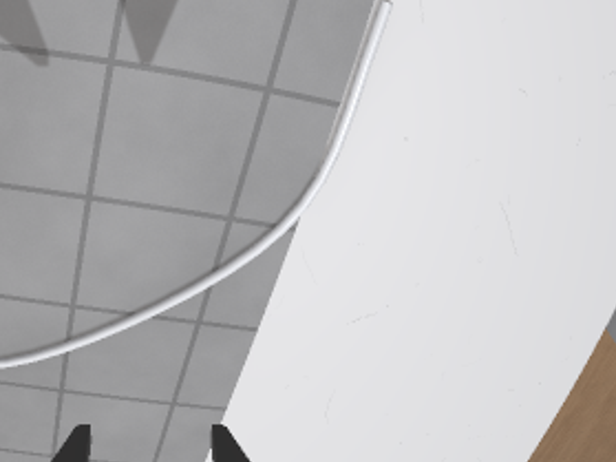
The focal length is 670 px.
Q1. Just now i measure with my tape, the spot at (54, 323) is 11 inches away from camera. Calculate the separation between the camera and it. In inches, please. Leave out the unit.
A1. 11

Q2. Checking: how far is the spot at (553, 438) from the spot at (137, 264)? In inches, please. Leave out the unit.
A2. 67.6

